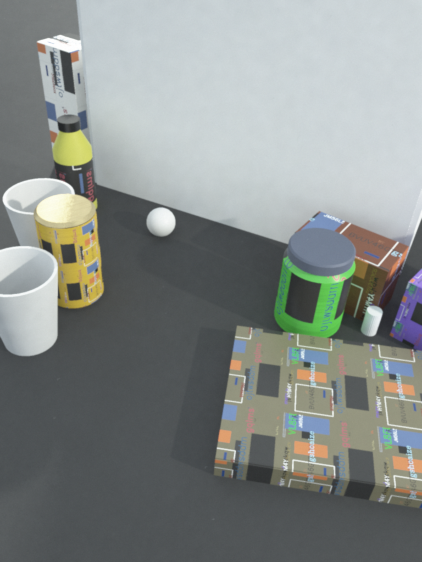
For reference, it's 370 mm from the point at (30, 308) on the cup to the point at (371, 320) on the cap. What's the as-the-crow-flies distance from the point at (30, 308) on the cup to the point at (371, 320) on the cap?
370 mm
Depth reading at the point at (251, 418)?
Approx. 516 mm
